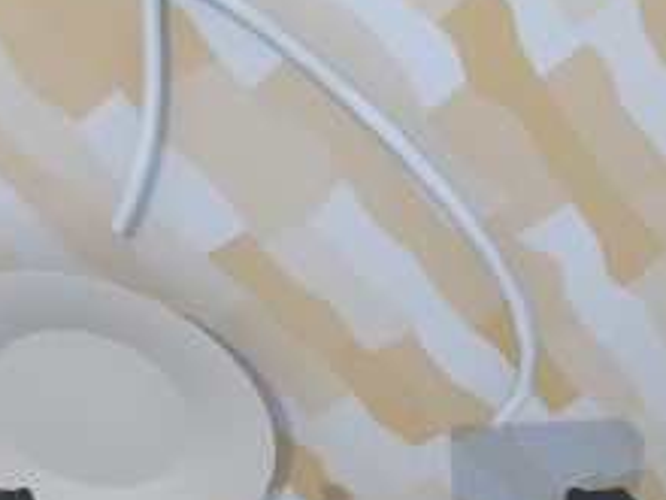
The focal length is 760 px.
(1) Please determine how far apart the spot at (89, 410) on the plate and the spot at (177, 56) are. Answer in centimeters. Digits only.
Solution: 15
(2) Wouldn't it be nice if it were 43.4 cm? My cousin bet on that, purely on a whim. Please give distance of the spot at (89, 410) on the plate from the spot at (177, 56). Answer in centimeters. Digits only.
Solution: 15
